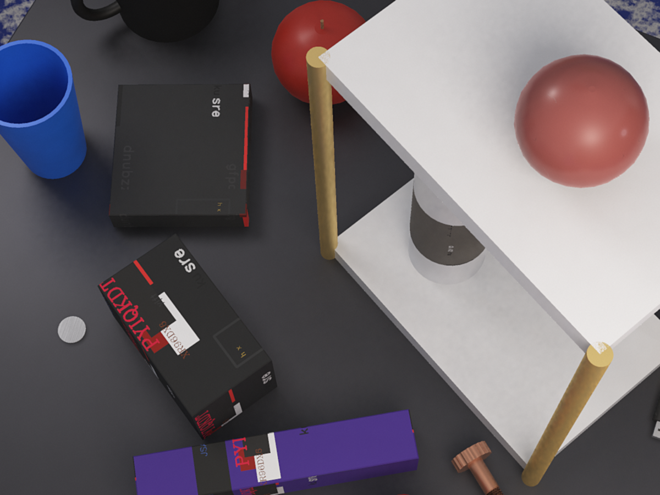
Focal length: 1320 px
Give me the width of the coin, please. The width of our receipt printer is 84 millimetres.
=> 22 millimetres
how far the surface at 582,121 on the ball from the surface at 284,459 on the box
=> 379 millimetres
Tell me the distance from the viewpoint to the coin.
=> 1015 millimetres
